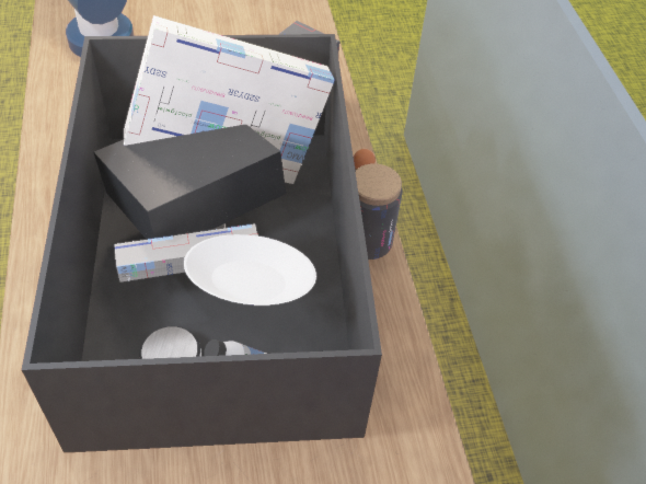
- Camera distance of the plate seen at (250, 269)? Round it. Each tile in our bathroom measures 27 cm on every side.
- 103 cm
